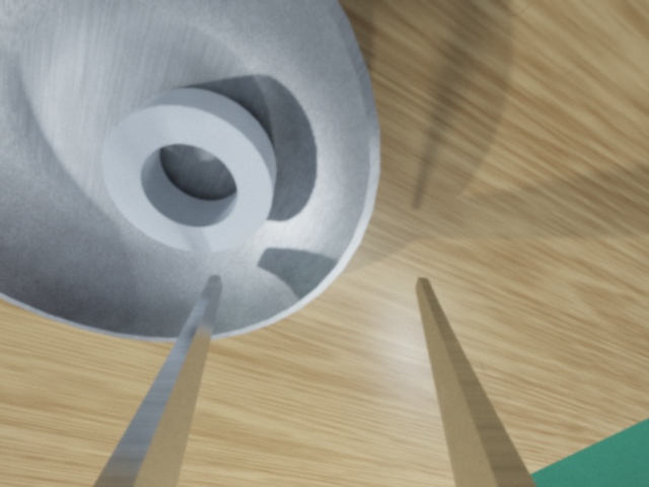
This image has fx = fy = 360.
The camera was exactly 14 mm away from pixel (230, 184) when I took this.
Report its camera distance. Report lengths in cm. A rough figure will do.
Roughly 14 centimeters. The 14 mm figure must have the wrong number or unit.

